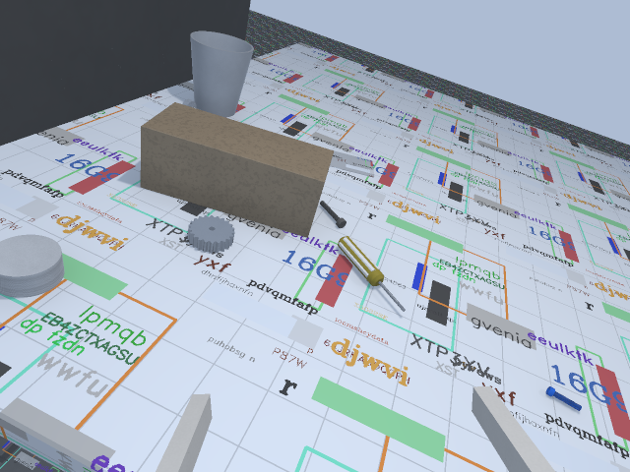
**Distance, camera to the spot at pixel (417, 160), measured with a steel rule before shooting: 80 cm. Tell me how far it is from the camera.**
80 cm

